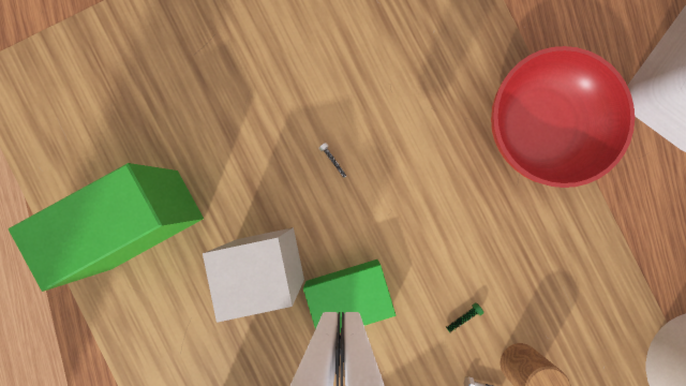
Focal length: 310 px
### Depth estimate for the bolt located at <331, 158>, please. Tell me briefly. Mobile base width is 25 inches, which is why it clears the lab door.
Roughly 9.2 inches from the viewpoint.

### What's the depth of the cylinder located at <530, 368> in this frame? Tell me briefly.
The depth is 8.2 inches.

